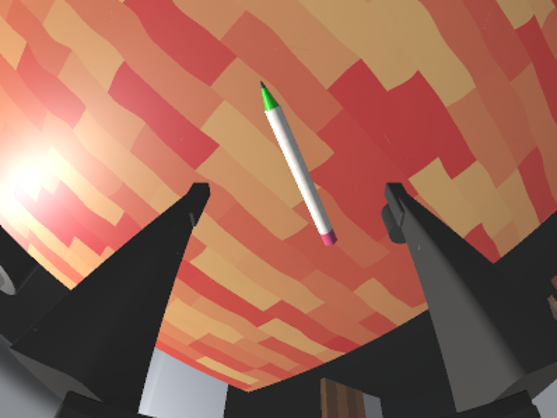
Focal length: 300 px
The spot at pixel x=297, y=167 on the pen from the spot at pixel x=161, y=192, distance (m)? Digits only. 0.105
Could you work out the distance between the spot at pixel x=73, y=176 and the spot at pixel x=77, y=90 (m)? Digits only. 0.076
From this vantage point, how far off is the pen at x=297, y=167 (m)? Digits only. 0.189
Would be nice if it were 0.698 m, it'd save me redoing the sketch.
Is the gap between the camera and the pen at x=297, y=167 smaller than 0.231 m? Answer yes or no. Yes
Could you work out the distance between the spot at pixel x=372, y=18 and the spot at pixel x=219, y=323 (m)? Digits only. 0.302
